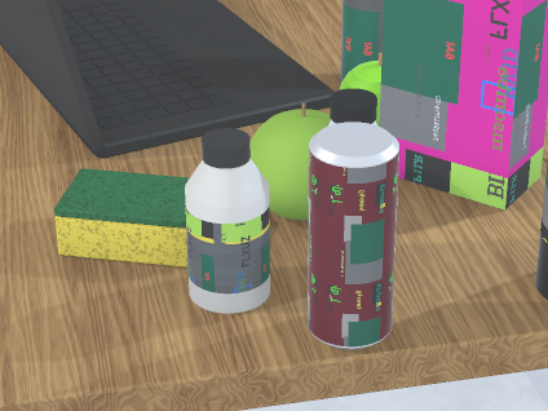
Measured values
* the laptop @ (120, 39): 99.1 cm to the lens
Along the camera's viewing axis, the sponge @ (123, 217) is 73.6 cm out.
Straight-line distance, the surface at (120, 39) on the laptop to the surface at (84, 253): 27.9 cm.
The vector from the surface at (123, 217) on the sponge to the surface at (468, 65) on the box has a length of 20.7 cm.
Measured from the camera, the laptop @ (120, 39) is 99.1 cm away.
